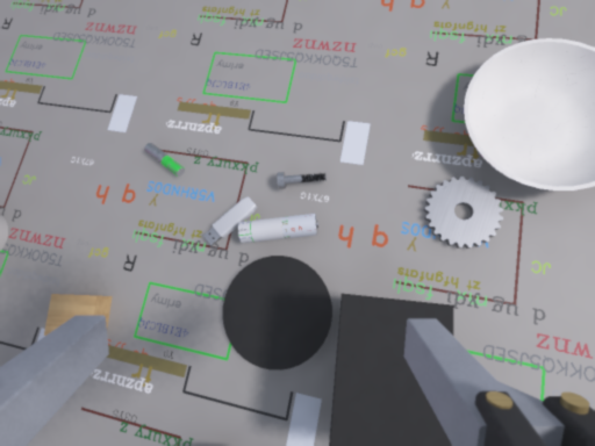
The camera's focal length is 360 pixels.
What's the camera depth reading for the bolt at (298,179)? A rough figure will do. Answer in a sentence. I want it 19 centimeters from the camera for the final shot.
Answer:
Measured from the camera, the bolt at (298,179) is 31 centimeters away.
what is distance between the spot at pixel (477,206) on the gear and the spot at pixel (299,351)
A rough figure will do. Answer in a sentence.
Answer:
The straight-line distance between the spot at pixel (477,206) on the gear and the spot at pixel (299,351) is 18 centimeters.
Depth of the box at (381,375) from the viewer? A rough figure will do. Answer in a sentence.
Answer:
The box at (381,375) is at a depth of 20 centimeters.
